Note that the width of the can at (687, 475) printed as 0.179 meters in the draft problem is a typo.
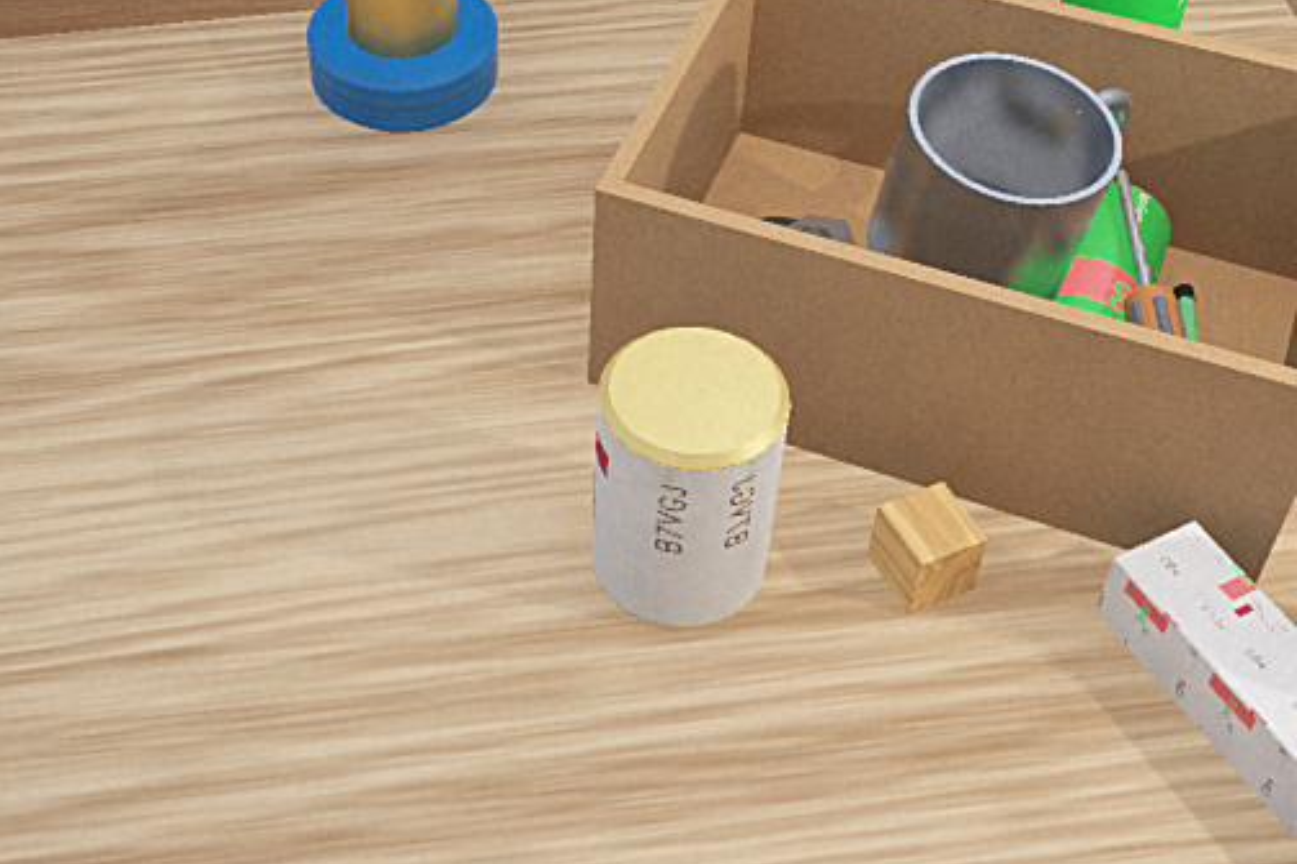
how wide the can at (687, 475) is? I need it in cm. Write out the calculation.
Depth ≈ 77.8 cm
Edge pixels: (597, 473), (777, 481)
Apparent size = sqrt((777 - 597)^2 + (481 - 473)^2) = 180 px
Focal length ≈ 1990 px
True size = depth * apparent size / focal length = 77.8 * 180 / 1990 = 7.0 cm
